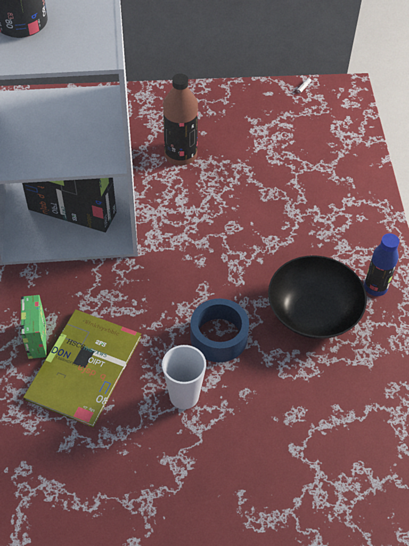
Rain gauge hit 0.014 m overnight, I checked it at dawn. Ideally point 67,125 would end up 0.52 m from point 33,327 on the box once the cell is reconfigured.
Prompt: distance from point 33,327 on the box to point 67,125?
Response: 0.35 m

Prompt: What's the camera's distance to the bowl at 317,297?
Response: 1.57 m

